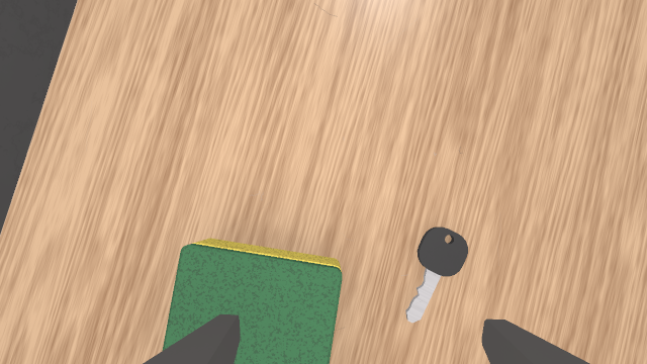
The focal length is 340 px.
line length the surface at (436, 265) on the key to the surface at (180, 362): 0.11 m
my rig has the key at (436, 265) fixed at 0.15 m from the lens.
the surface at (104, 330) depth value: 0.15 m
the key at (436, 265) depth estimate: 0.15 m
